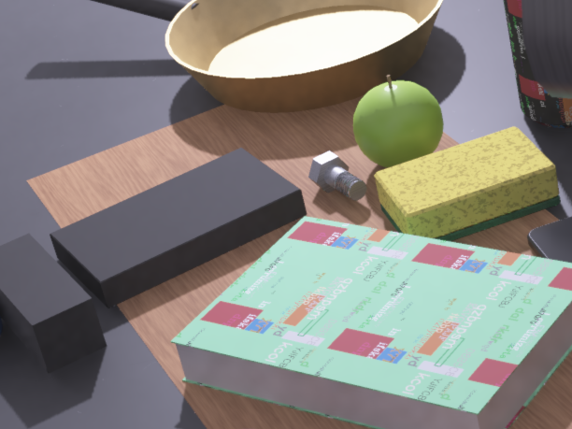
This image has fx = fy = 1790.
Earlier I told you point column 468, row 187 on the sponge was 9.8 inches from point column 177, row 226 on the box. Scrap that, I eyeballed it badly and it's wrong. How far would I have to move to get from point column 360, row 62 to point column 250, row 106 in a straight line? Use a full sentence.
The distance from point column 360, row 62 to point column 250, row 106 is 4.1 inches.

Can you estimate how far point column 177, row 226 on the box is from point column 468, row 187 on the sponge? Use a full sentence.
The direct distance between point column 468, row 187 on the sponge and point column 177, row 226 on the box works out to 8.4 inches.

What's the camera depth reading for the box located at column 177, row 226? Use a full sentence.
Relative to the camera, the box located at column 177, row 226 sits at a depth of 50.3 inches.

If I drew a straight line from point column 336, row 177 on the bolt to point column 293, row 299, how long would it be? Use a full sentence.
A string stretched from point column 336, row 177 on the bolt to point column 293, row 299 would measure 7 inches.

